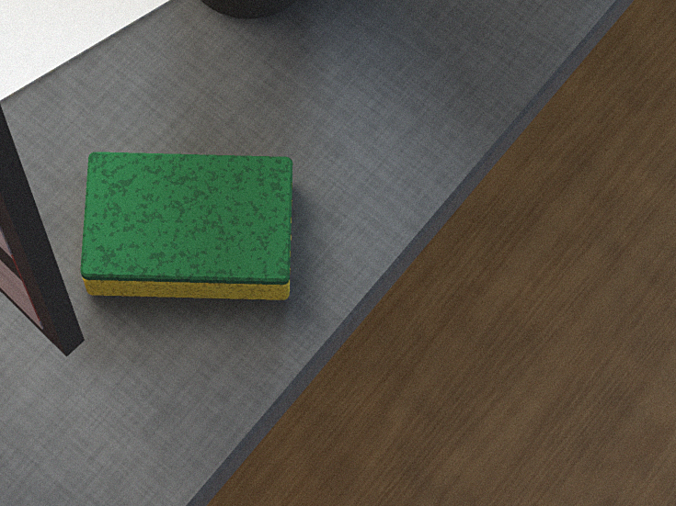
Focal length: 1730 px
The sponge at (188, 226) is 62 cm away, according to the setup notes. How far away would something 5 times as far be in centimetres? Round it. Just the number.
310
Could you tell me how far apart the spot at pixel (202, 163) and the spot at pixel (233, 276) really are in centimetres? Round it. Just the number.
5
